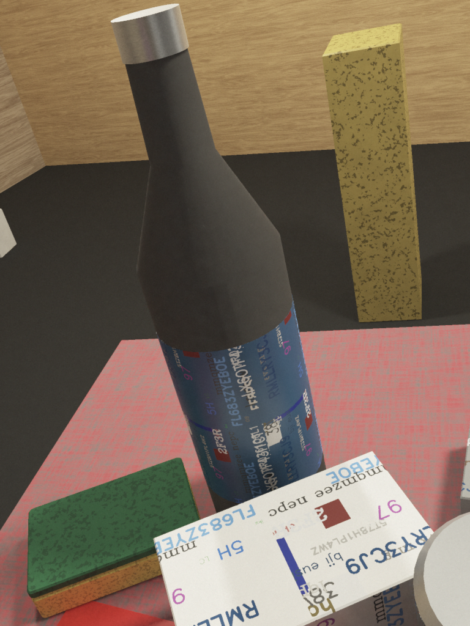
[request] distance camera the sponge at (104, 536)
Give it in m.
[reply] 0.399 metres
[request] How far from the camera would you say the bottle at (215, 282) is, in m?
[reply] 0.302 metres
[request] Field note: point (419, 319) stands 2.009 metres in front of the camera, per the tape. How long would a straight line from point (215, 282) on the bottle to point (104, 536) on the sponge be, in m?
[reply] 0.194 metres
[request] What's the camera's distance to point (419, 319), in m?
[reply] 2.009 metres
